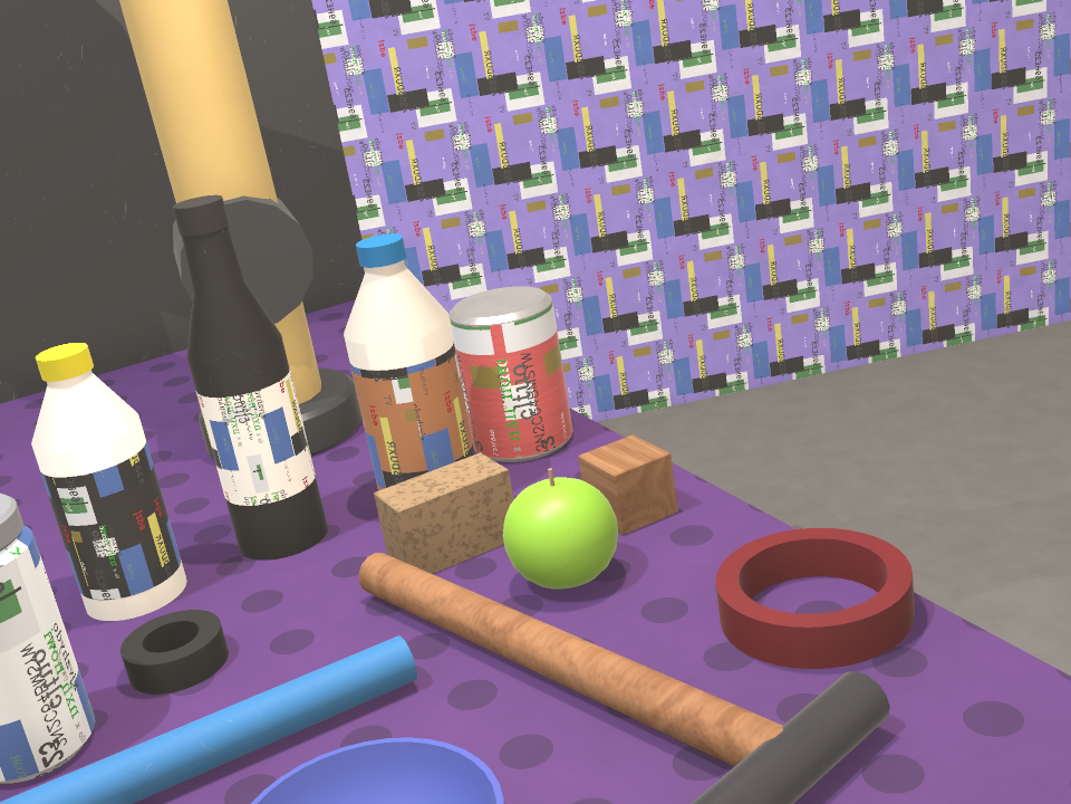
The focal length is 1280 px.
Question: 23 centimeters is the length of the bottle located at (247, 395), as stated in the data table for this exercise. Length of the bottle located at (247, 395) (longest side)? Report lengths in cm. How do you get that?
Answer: Actual size ≈ 23.0 cm, as given
Answer: 23.0 cm
